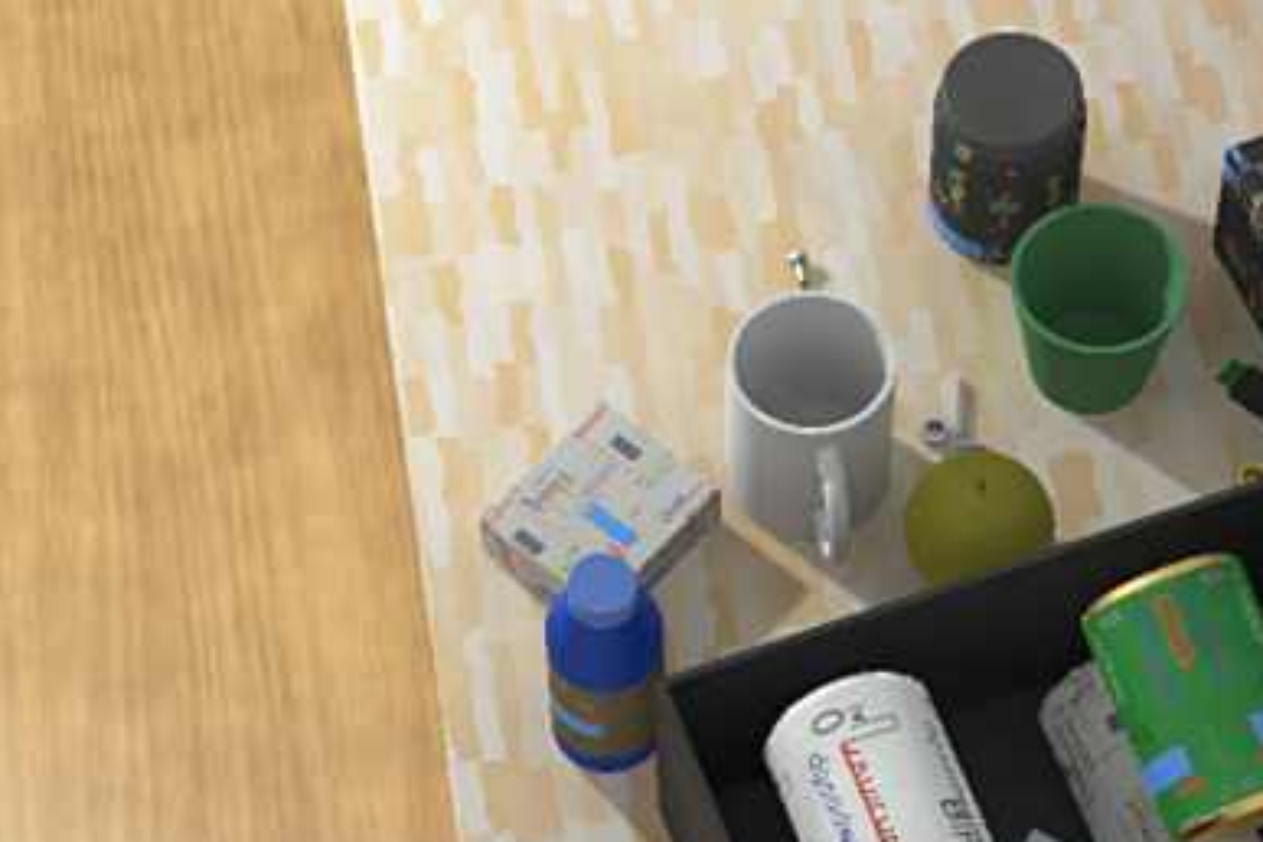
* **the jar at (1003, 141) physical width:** 0.07 m
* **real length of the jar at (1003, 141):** 0.11 m
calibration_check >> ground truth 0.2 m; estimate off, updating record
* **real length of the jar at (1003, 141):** 0.2 m
